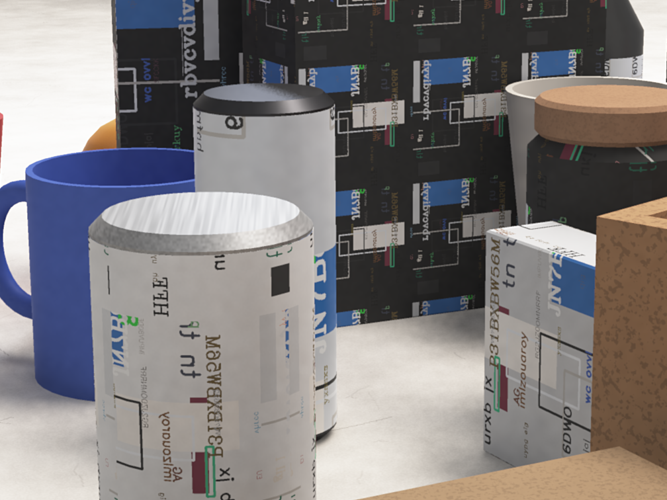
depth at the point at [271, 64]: 83.7 cm
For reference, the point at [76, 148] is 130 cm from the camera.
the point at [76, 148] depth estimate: 130 cm
